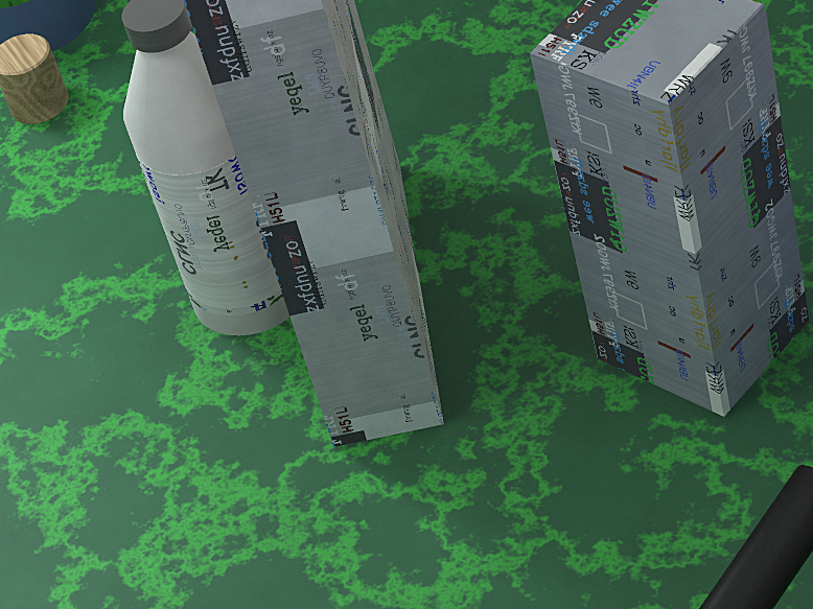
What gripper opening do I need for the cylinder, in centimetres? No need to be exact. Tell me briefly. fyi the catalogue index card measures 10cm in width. Somewhere near 3cm.
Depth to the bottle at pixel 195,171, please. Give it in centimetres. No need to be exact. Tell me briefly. Roughly 119cm.
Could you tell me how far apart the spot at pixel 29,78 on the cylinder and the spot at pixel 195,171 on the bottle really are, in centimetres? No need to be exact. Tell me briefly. Looks like 24cm.
